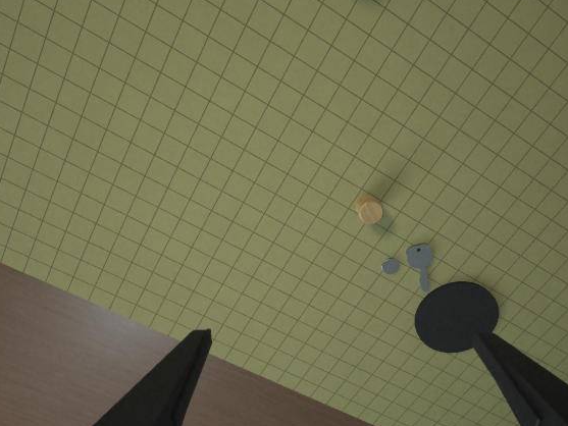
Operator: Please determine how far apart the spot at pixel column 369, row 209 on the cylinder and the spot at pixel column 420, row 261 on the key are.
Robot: about 88mm
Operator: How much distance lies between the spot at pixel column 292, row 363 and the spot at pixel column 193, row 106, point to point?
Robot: about 295mm
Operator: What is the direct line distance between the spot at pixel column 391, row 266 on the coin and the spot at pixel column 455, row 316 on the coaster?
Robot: about 96mm
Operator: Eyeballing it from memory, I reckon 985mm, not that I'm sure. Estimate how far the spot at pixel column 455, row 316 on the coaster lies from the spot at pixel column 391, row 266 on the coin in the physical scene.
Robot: about 96mm
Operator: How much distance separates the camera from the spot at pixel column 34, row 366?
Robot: about 1242mm
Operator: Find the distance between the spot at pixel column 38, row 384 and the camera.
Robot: about 1272mm
